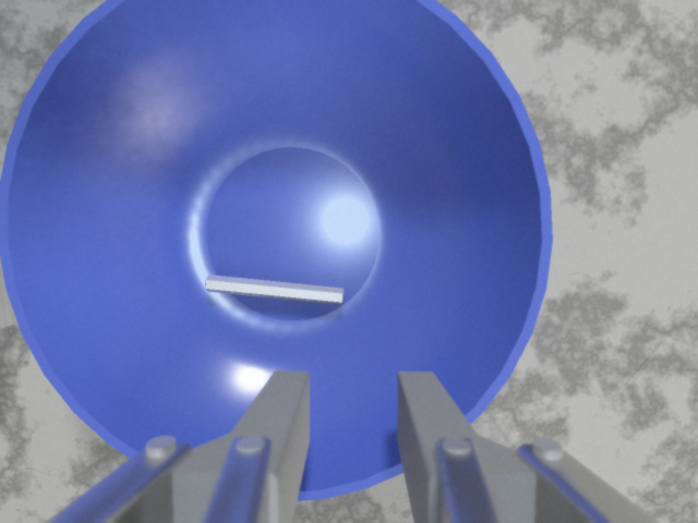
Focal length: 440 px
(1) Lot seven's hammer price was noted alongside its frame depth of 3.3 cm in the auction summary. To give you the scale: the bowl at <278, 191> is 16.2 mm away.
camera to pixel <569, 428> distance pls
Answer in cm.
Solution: approximately 17.3 cm
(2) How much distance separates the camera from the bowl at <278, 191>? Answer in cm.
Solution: I think there's been a mix-up: it looks like 16.2 cm, not 16.2 mm.
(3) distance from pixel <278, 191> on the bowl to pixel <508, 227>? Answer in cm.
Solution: approximately 8.1 cm
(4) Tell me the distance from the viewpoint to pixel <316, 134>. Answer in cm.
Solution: approximately 15.9 cm
